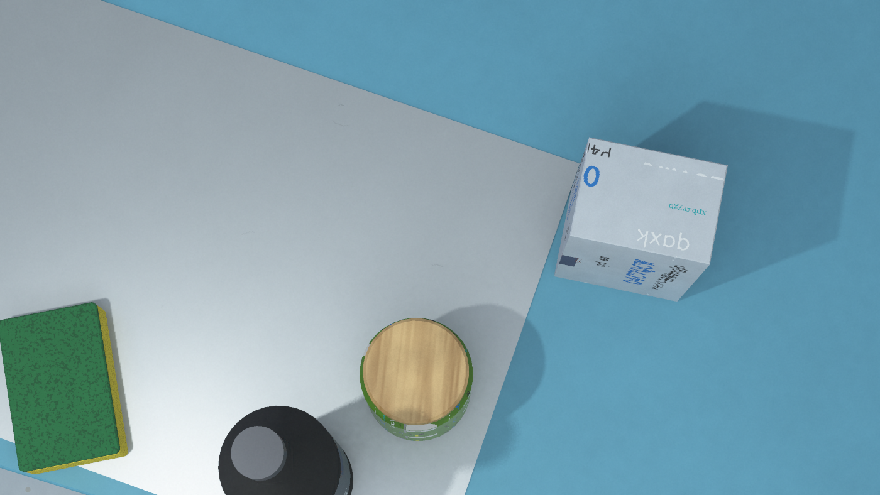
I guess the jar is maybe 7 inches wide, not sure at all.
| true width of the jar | 3 inches |
